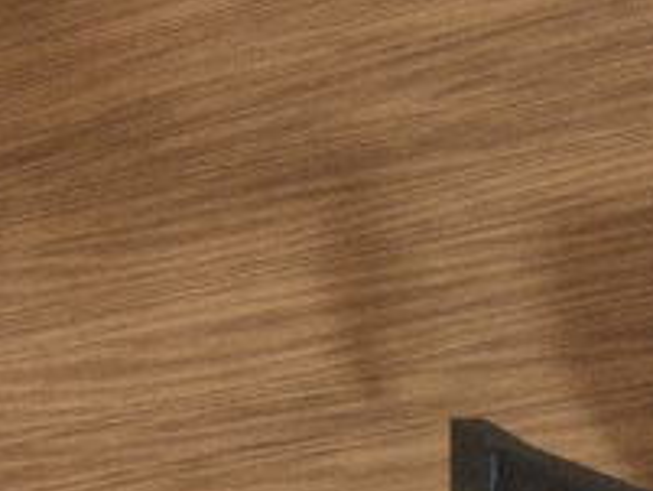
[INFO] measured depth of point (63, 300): 24.3 centimetres
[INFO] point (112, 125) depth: 28.7 centimetres
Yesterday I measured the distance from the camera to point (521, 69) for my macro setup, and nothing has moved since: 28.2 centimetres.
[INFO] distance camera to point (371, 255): 24.8 centimetres
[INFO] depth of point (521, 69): 28.2 centimetres
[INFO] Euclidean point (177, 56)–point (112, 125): 4.2 centimetres
